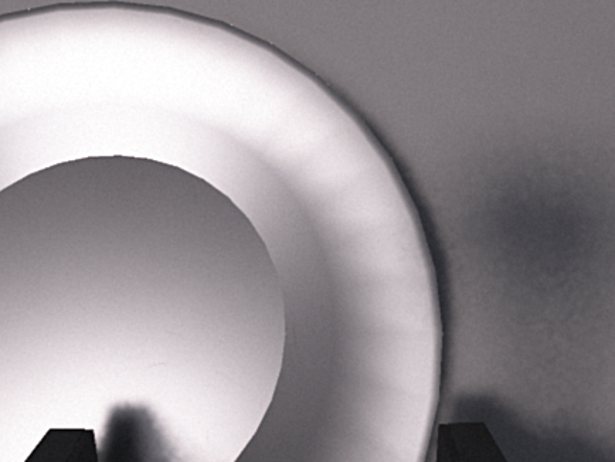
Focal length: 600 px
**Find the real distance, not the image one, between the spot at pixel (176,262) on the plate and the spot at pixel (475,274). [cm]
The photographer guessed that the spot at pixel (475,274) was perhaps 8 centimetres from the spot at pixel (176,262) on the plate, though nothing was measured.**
9 cm.

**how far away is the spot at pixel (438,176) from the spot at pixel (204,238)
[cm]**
7.6 cm.

